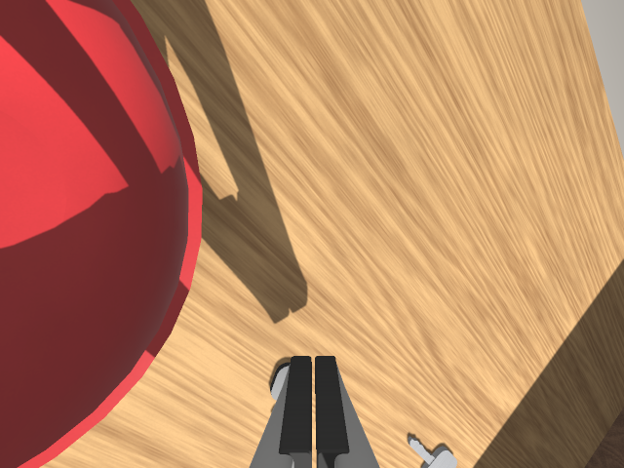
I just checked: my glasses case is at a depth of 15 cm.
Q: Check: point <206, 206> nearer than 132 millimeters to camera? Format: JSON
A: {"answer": true}
